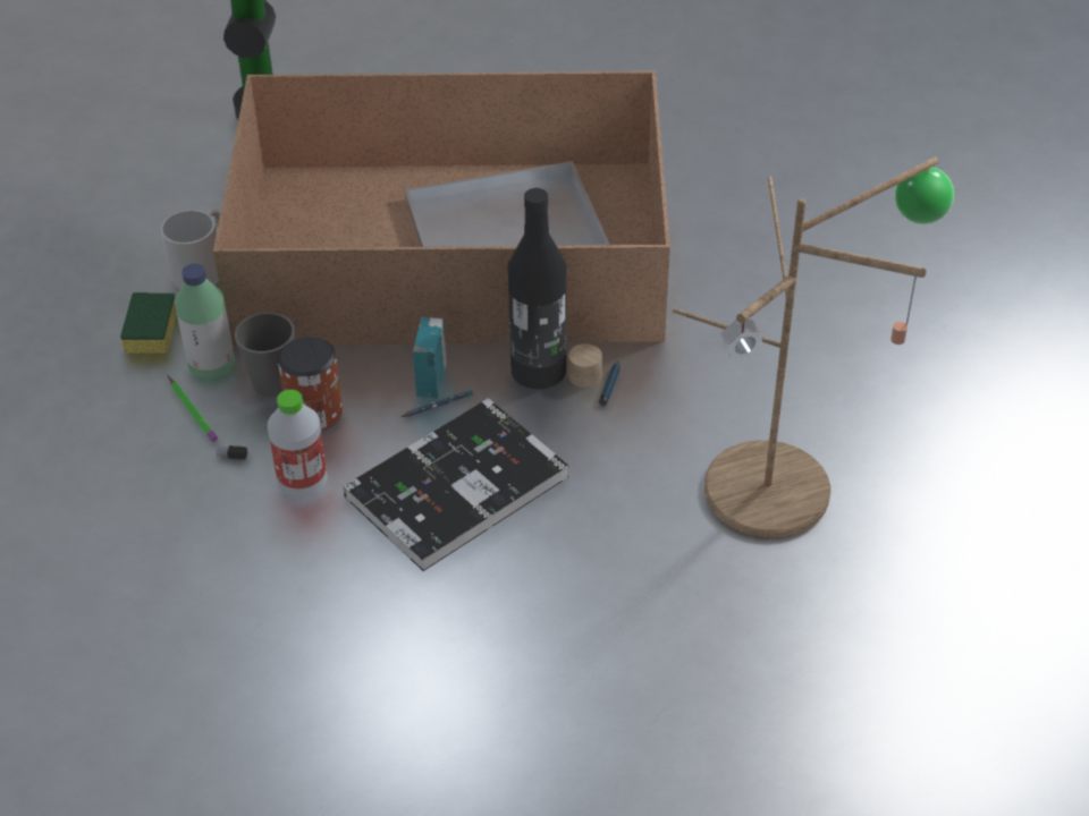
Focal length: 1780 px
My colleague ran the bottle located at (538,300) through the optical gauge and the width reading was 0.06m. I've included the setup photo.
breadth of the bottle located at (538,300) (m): 0.06
